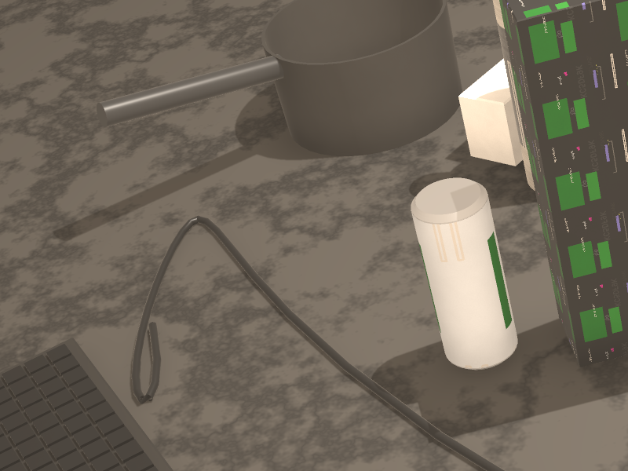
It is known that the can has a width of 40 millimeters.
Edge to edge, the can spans 40 millimeters.
